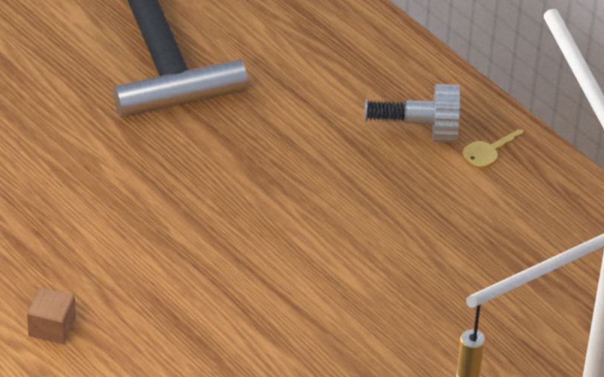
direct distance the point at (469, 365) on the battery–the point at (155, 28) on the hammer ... 0.8 m
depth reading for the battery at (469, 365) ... 1.6 m
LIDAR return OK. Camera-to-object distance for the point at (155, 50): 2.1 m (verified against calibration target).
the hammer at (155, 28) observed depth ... 2.1 m
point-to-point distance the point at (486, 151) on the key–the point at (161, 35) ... 0.3 m
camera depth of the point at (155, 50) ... 2.1 m
